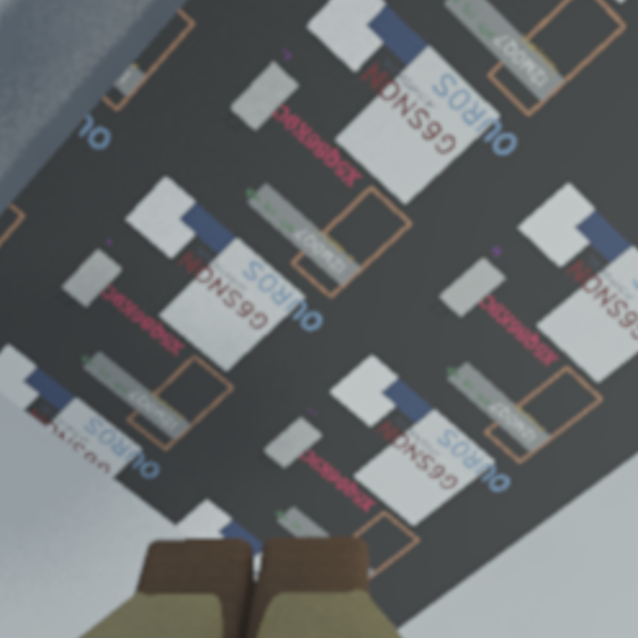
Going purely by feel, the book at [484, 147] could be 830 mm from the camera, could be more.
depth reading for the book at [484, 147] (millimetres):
222
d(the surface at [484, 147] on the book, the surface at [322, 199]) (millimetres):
31
